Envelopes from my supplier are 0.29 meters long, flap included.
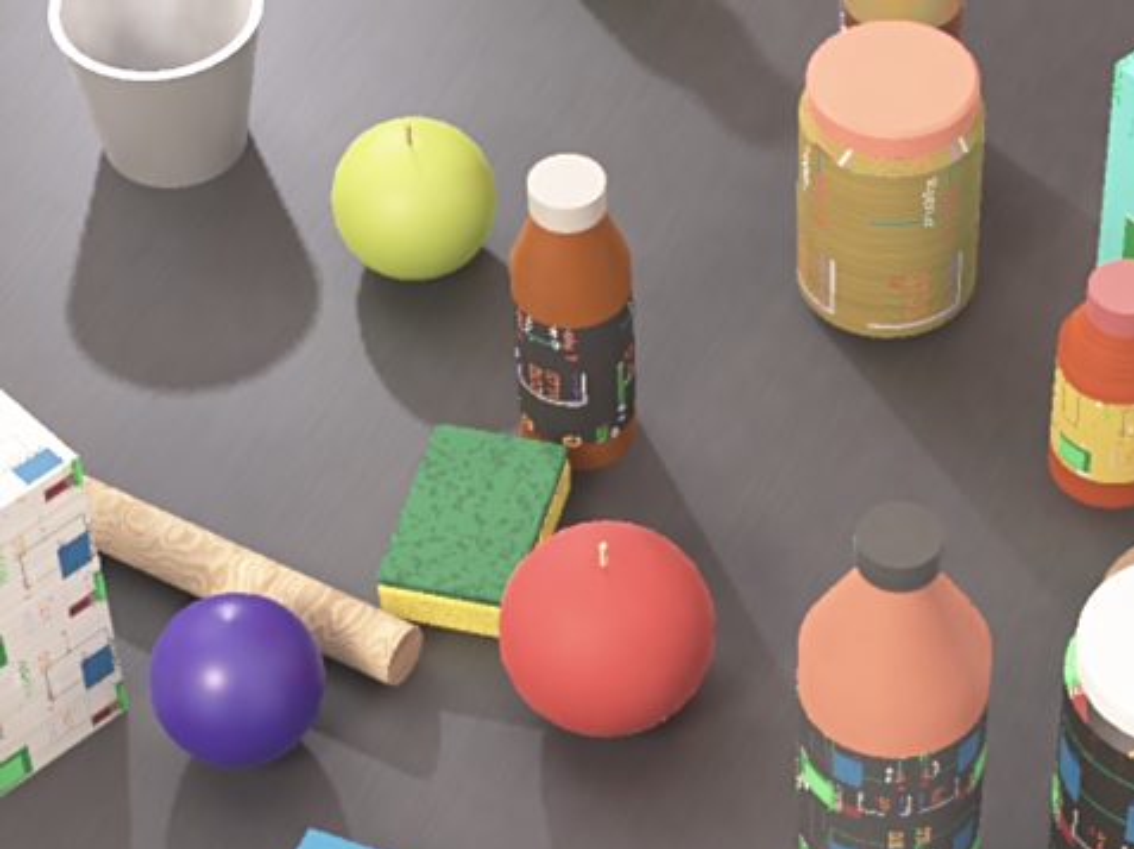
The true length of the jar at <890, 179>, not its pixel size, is 0.13 meters.
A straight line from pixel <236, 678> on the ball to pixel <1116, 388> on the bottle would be 0.36 meters long.
